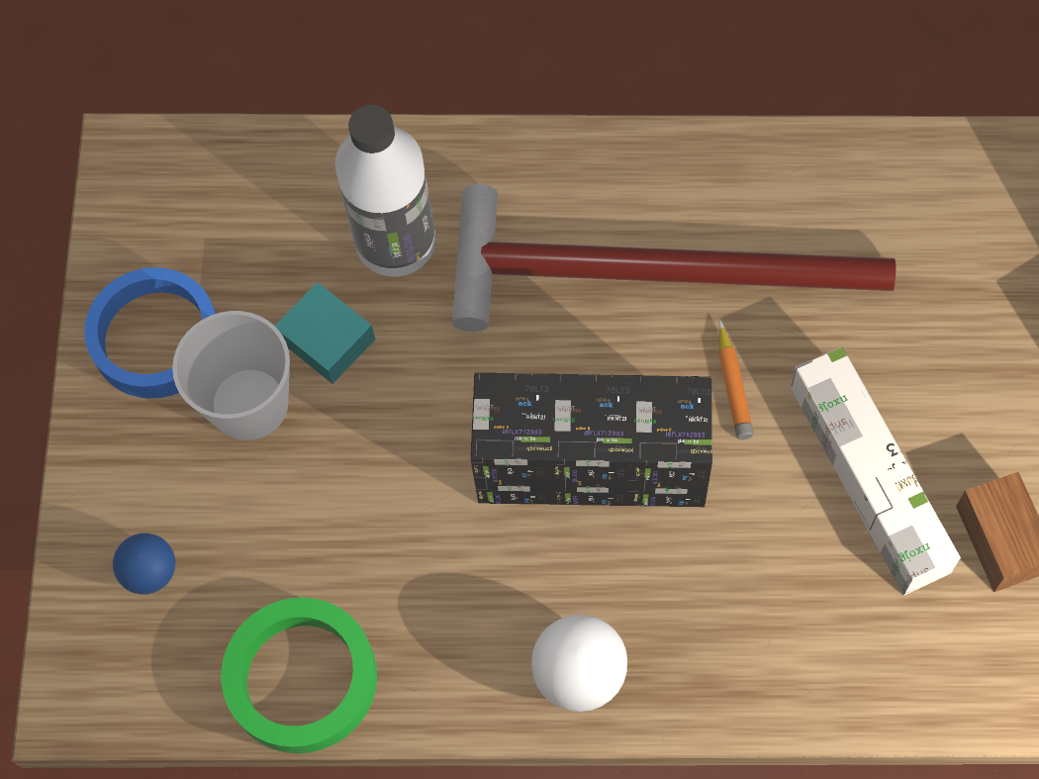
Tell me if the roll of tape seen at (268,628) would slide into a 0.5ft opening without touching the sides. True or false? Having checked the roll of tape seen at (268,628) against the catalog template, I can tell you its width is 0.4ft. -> True
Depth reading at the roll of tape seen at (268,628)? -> ~5.2ft
